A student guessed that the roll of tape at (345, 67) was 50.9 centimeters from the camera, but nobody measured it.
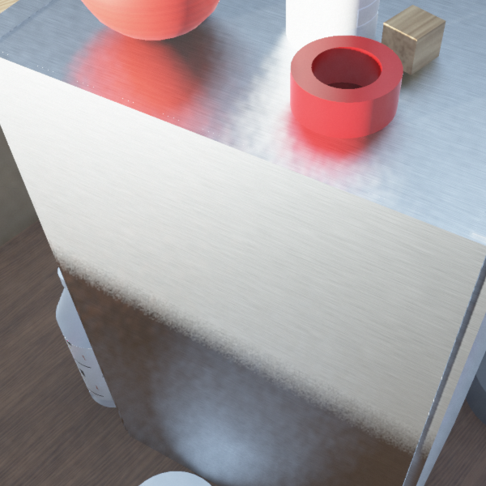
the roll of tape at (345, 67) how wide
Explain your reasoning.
Distance ≈ 30.8 cm
Endpoints: (290, 86), (400, 86)
Apparent span = 400 - 290 = 110 px
Focal length ≈ 690 px
Real span = distance × apparent span / focal length = 30.8 × 110 / 690 = 4.9 cm
